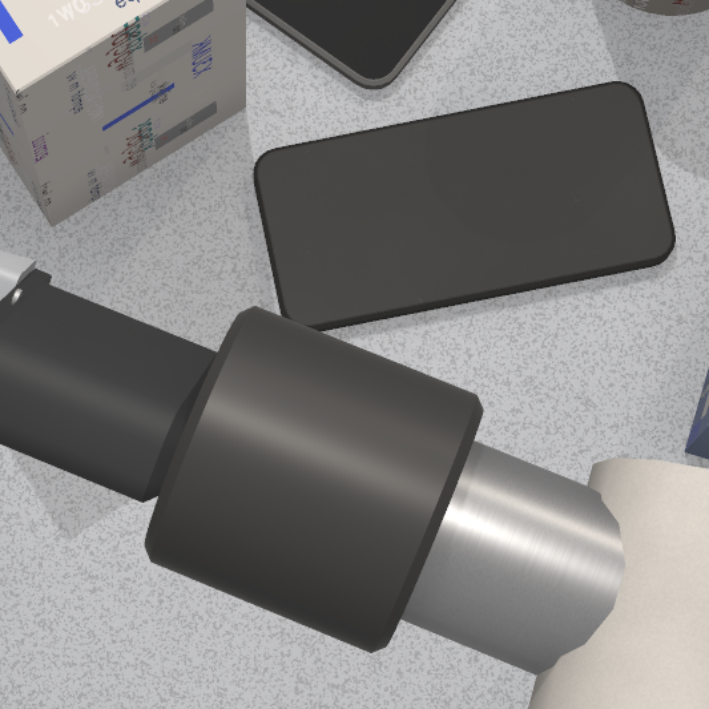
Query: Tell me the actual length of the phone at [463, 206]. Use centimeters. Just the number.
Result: 14.9
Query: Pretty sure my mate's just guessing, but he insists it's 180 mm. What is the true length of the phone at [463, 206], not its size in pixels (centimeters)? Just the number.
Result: 14.9
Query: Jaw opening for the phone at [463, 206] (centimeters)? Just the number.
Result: 7.2
